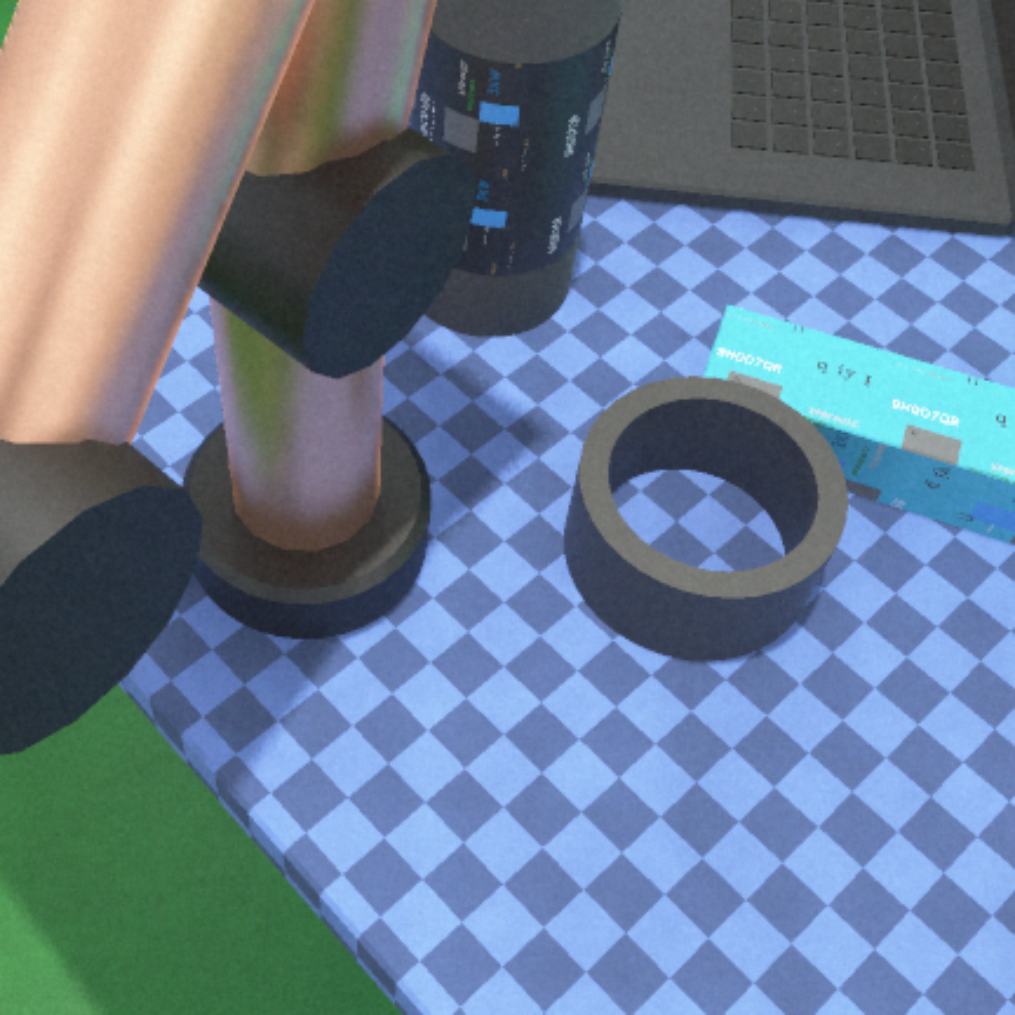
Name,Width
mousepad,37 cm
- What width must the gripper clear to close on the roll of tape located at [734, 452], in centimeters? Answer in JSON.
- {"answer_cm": 9.3}
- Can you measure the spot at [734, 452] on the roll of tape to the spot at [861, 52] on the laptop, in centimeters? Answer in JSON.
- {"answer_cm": 26.7}
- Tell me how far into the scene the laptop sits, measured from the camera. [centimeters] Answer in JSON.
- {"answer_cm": 71.5}
